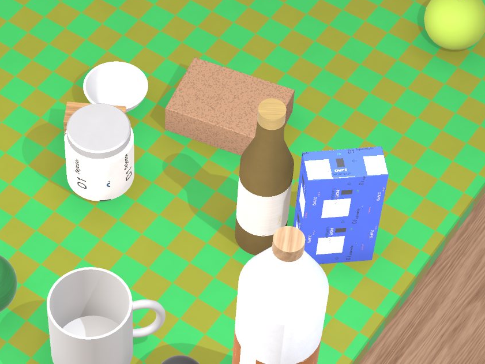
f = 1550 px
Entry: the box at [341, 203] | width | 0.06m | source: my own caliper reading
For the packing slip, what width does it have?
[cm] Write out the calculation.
Real span = 6.0 cm, as given
No estimate is needed, so the answer is 6.0 cm.
